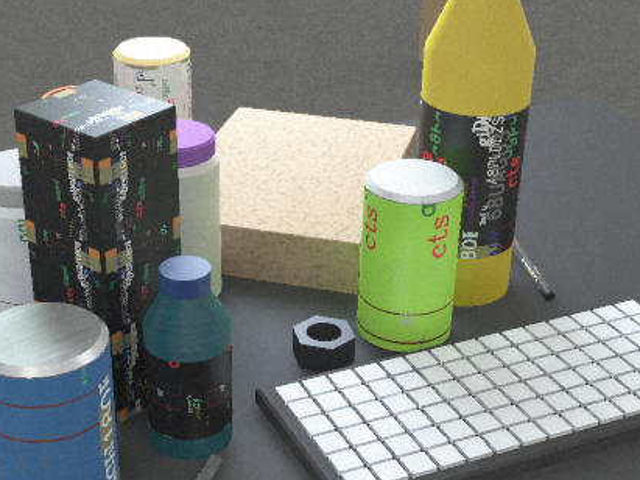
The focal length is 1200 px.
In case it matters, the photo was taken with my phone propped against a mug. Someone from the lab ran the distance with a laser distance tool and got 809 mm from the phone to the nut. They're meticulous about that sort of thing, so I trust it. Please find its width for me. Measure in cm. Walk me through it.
Depth ≈ 80.9 cm (as stated)
Opposite edges: (293, 344), (354, 344)
Apparent span = 354 − 293 = 61 px
Physical span = depth × apparent span ÷ focal length = 80.9 × 61 ÷ 1200 = 4.1 cm
